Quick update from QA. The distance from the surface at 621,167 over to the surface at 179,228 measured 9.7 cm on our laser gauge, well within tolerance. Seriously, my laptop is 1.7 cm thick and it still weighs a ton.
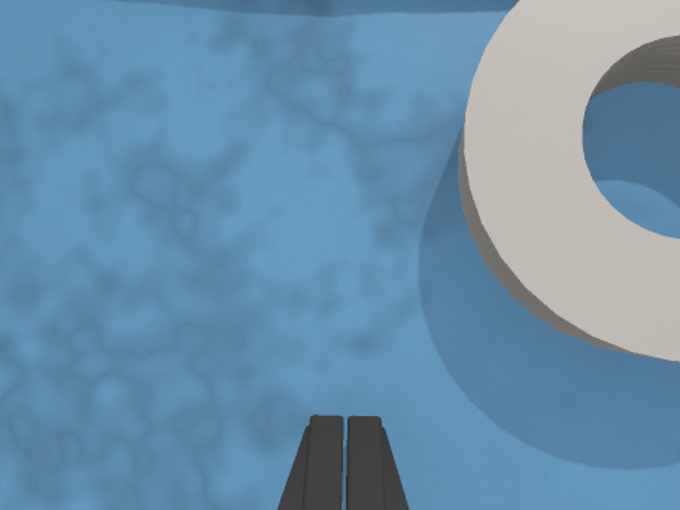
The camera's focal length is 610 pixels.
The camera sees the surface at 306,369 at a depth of 13.2 cm.
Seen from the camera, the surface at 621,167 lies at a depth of 12.7 cm.
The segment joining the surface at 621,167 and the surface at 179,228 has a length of 9.7 cm.
